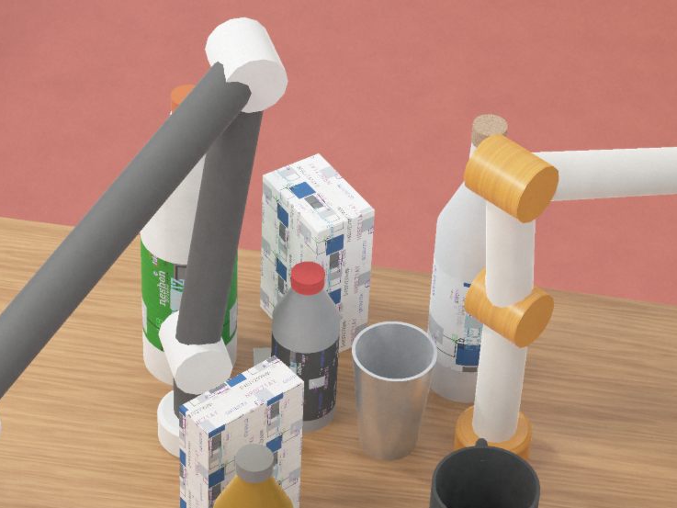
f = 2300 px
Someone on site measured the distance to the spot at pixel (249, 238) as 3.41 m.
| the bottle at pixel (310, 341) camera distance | 1.96 m |
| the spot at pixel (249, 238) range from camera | 3.41 m |
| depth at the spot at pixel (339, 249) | 2.02 m |
